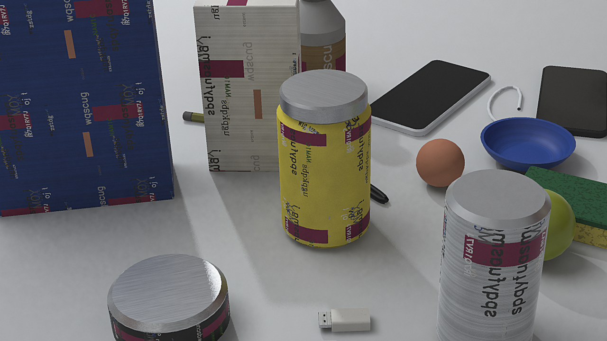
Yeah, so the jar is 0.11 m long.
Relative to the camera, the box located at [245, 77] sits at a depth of 0.598 m.
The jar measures 0.055 m across.
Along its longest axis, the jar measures 0.11 m.
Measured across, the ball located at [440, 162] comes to 0.032 m.
